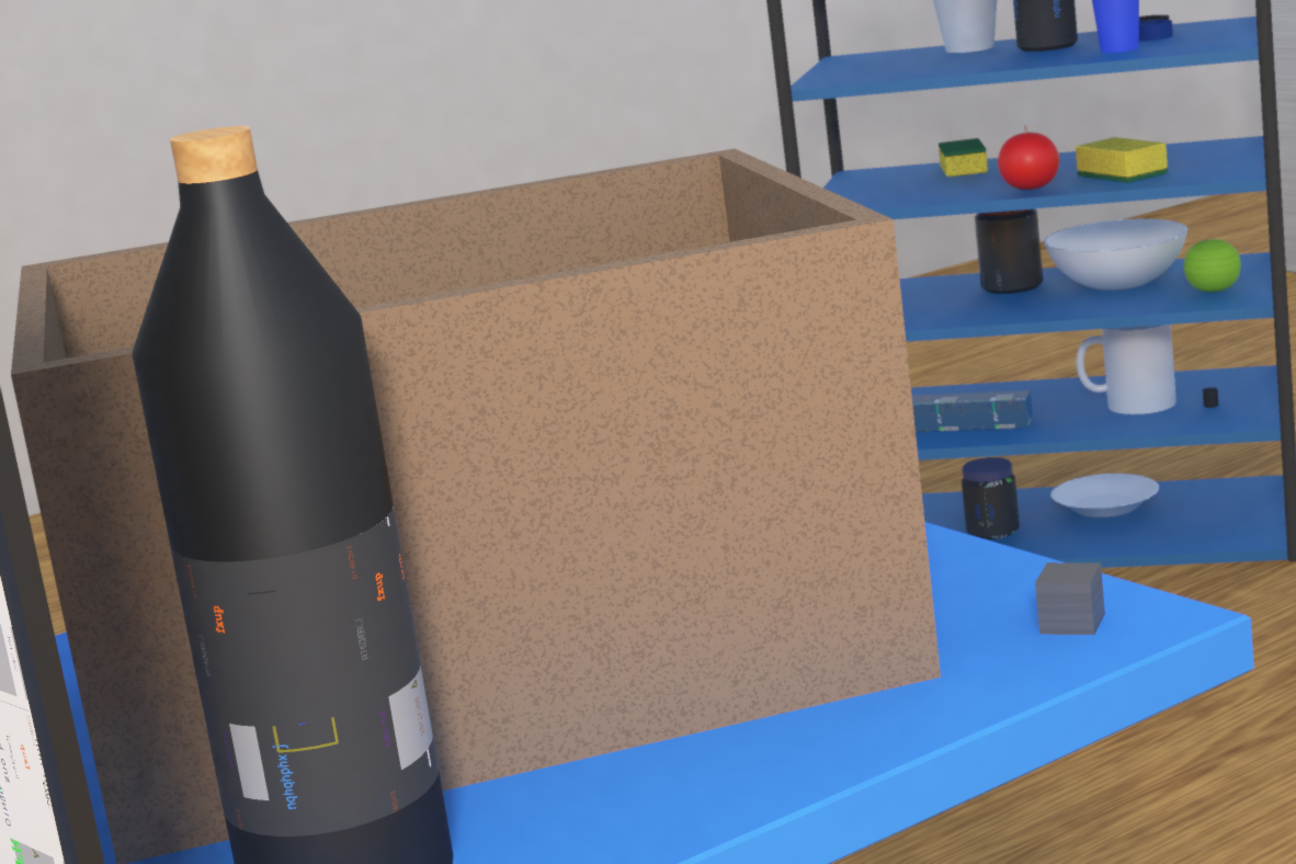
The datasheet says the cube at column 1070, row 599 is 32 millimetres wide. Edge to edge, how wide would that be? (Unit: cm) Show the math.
True span = 3.2 cm (given)
No estimate is needed, so the answer is 3.2 cm.
